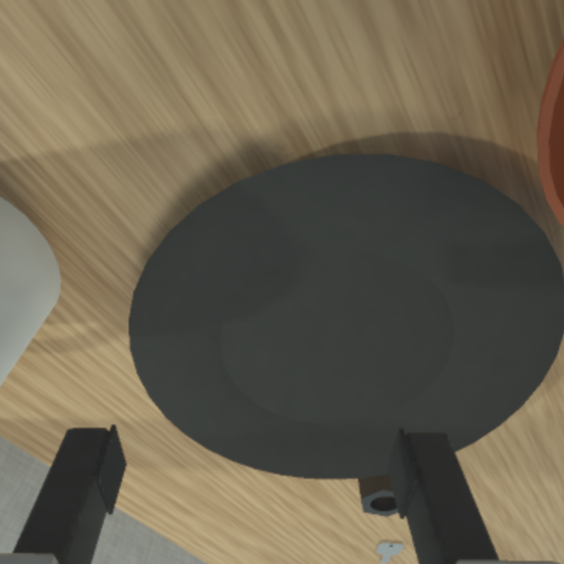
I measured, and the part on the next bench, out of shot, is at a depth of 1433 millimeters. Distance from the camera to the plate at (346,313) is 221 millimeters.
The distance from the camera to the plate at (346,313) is 221 millimeters.
